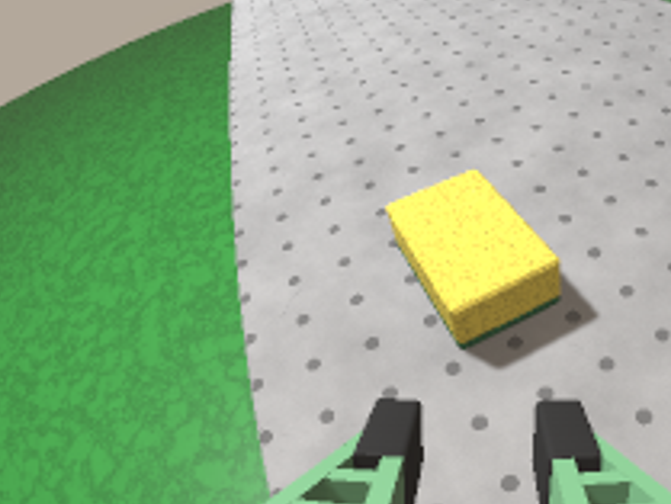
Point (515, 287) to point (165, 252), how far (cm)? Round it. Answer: around 173 cm
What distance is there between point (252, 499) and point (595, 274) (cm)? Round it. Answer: around 103 cm
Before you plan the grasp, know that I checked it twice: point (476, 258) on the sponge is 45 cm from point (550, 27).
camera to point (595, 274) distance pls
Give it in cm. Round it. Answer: around 32 cm
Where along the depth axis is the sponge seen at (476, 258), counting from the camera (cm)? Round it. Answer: around 31 cm
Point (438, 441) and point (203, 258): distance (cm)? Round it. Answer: around 168 cm
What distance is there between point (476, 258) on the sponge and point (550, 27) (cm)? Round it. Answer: 45 cm
